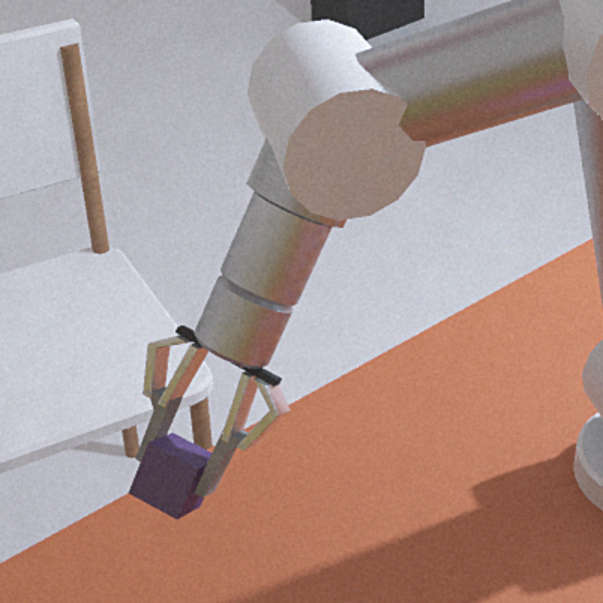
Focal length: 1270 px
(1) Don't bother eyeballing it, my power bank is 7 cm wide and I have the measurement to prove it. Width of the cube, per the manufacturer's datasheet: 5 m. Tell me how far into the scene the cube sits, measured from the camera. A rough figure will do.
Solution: Looks like 99 cm.
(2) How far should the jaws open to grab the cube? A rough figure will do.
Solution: Roughly 5 cm. The 5 m figure must have the wrong number or unit.
